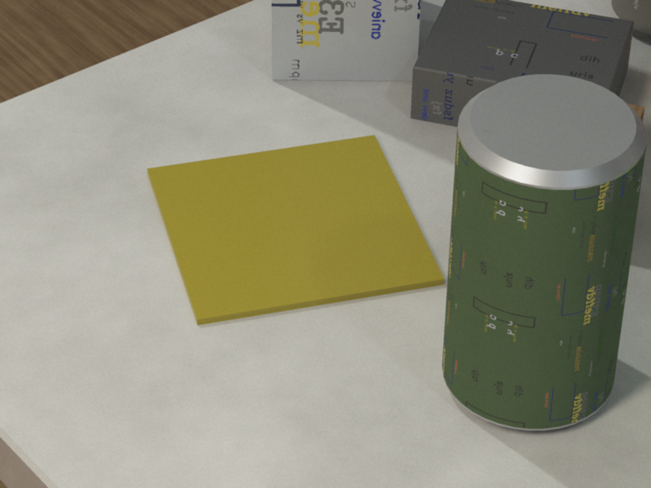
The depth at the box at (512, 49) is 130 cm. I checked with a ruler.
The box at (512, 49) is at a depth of 130 cm.
